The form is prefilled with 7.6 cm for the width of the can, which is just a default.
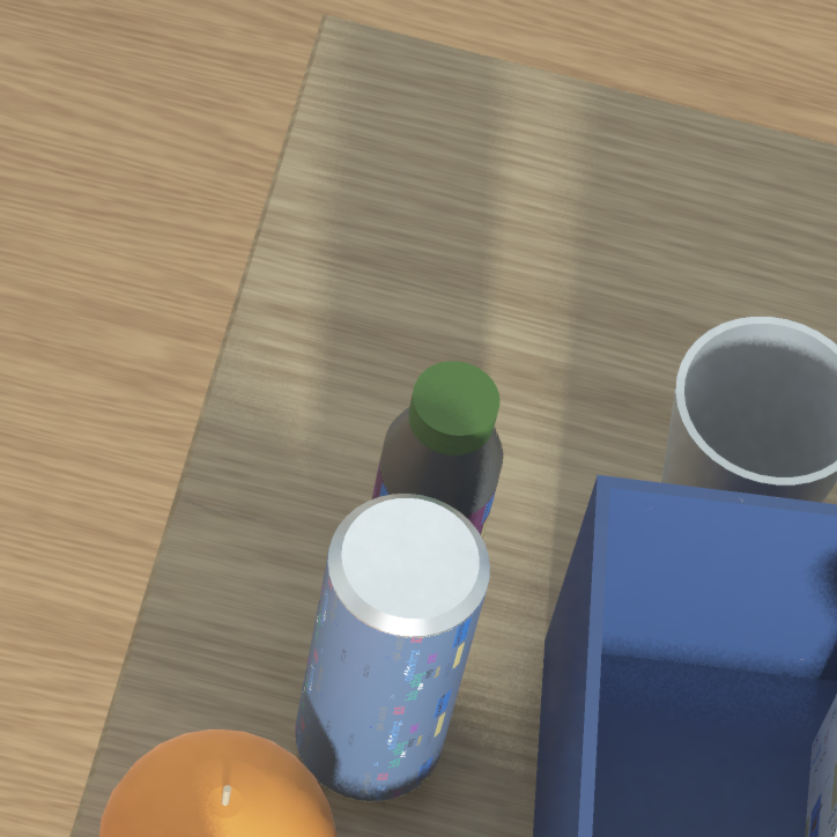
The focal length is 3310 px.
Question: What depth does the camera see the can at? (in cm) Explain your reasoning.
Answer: Physical size ≈ 5.2 cm
Opposite edges: (313, 627), (464, 668)
Size in the image = √((464 − 313)² + (668 − 627)²) = 156 px
Depth = focal length × physical size / size in the image = 3310 × 5.2 / 156 = 110.3 cm
